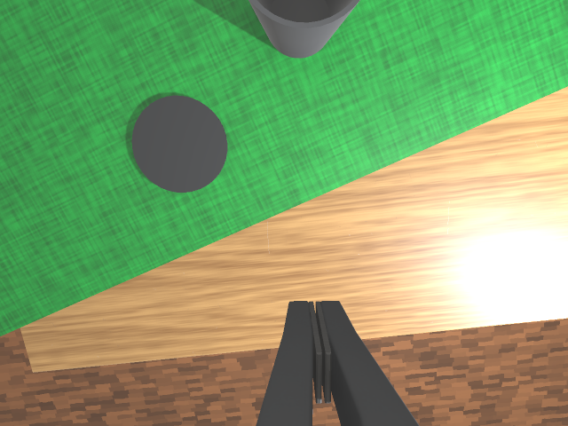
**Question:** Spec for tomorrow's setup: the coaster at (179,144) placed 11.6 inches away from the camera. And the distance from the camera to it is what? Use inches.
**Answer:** I'd estimate 10.5 inches.

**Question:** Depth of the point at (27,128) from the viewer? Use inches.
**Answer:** Depth: 10.6 inches.

